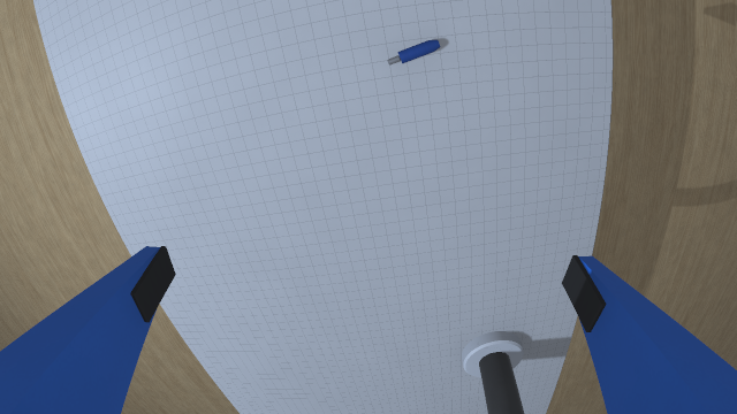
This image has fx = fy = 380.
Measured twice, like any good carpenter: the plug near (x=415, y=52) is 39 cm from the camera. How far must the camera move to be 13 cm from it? It works out to 26 cm.
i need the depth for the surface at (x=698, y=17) The depth is 100.9 cm.
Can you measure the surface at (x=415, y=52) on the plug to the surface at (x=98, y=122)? I get 45 cm.
